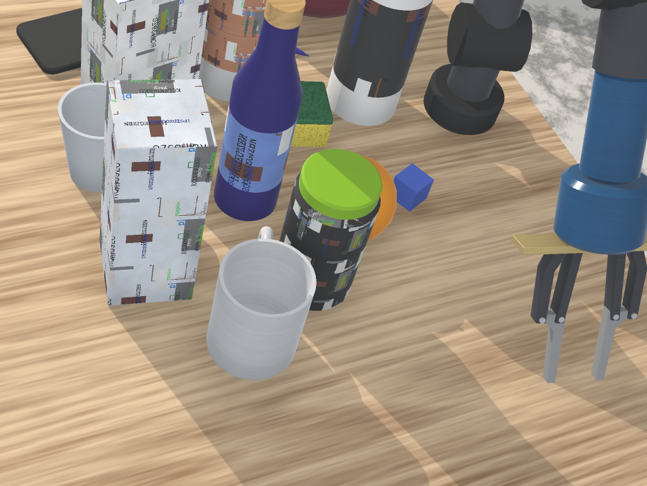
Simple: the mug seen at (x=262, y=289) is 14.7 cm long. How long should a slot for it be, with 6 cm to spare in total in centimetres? 20.7 cm
